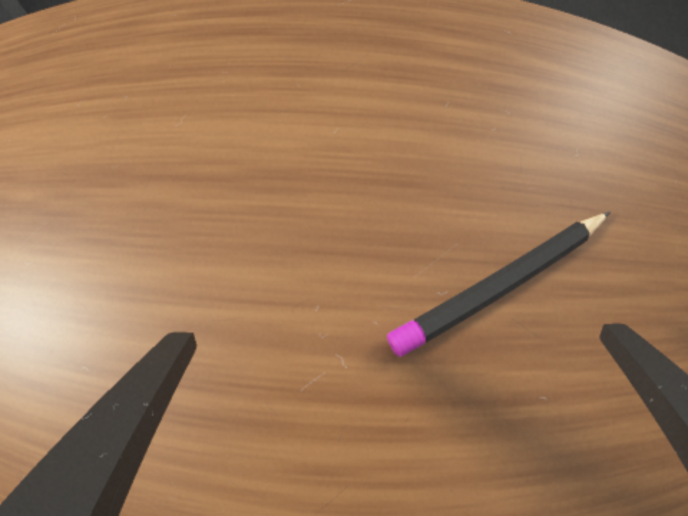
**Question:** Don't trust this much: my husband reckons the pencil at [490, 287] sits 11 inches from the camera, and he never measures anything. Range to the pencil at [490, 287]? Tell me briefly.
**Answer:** Approximately 5.2 inches.

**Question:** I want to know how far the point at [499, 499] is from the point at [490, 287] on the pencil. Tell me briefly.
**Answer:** Straight line: 3.2 inches.

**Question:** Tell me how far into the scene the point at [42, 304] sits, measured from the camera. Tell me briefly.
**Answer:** 5.3 inches from the camera.

